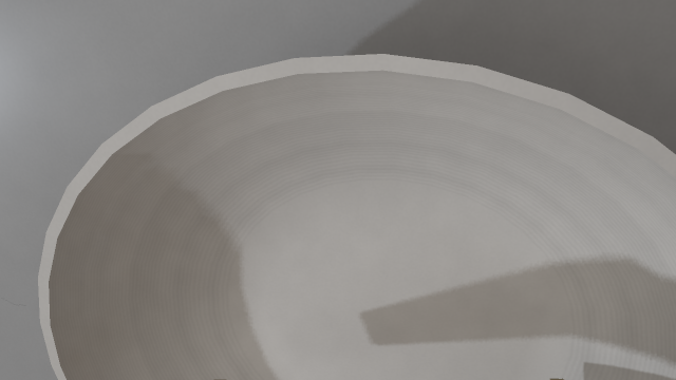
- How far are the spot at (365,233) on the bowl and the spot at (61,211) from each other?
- 7.7 cm
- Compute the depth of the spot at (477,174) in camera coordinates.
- 13.8 cm
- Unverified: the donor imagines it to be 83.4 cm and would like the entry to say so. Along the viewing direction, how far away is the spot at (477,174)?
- 13.8 cm
